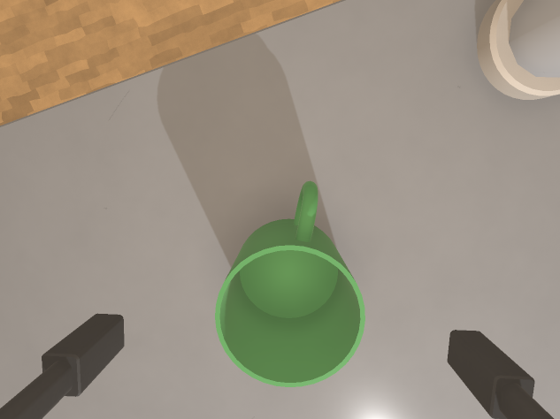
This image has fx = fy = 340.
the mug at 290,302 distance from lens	300 millimeters
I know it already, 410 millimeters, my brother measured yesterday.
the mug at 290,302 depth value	410 millimeters
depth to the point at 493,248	402 millimeters
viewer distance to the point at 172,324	422 millimeters
